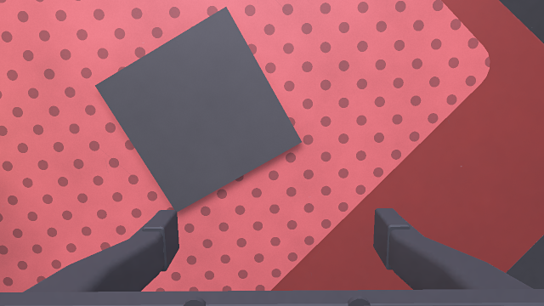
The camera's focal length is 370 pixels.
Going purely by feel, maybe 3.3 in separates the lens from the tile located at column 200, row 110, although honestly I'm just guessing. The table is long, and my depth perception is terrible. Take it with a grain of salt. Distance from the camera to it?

10 in

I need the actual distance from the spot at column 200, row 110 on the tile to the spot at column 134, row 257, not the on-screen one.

6.2 in

